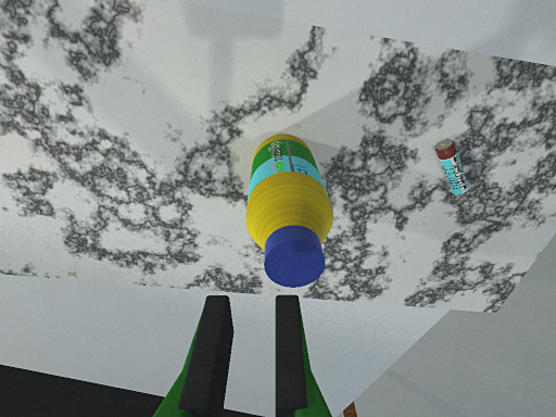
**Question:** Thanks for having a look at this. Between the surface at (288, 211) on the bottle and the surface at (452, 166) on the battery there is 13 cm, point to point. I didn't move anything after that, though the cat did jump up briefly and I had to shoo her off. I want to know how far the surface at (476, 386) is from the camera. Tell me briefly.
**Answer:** The camera is 144.5 cm from the surface at (476, 386).

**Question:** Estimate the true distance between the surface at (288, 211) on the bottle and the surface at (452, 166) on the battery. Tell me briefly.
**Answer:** No need to estimate: it's 13 cm.

